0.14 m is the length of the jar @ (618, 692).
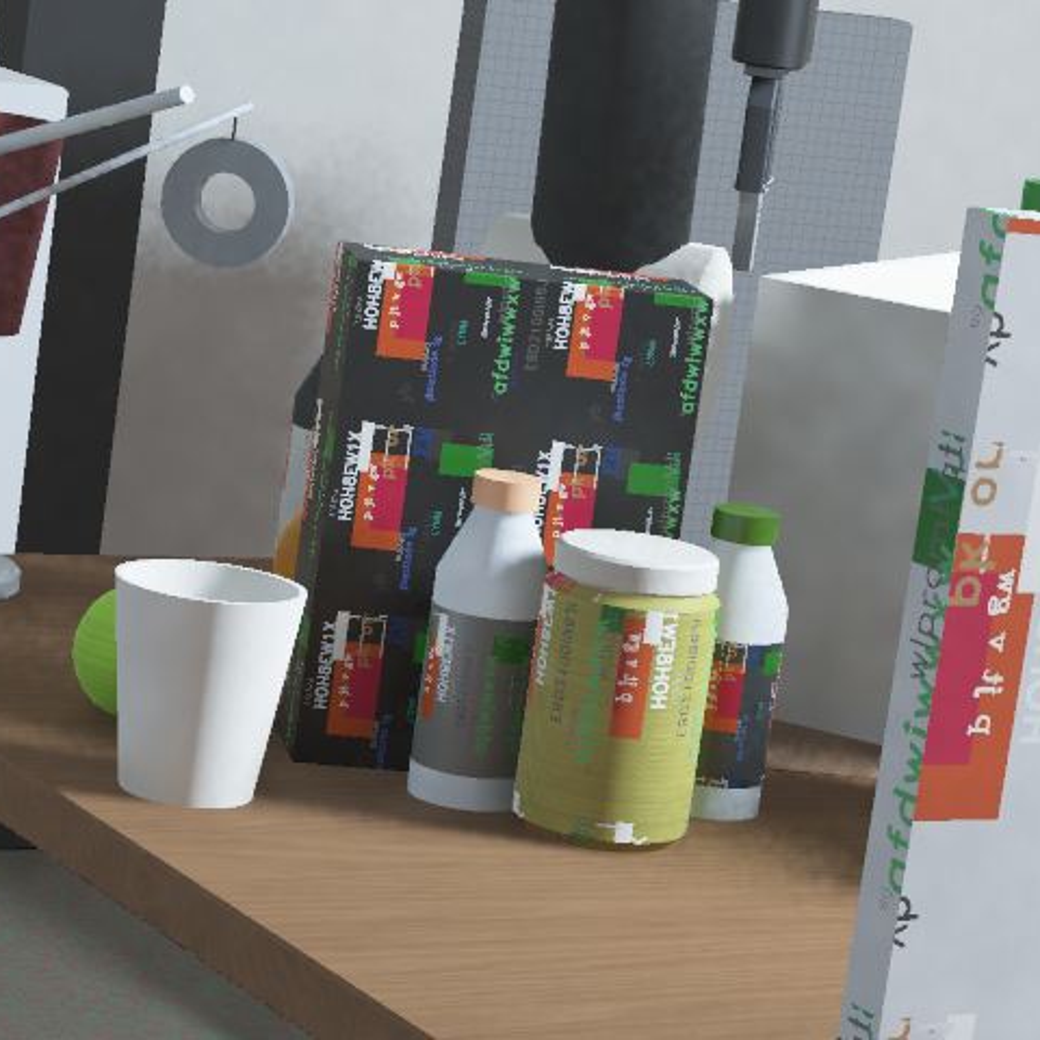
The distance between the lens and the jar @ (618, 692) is 1.8 m.
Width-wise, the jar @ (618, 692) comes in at 0.08 m.
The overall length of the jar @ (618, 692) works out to 0.14 m.
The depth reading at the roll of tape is 2.21 m.
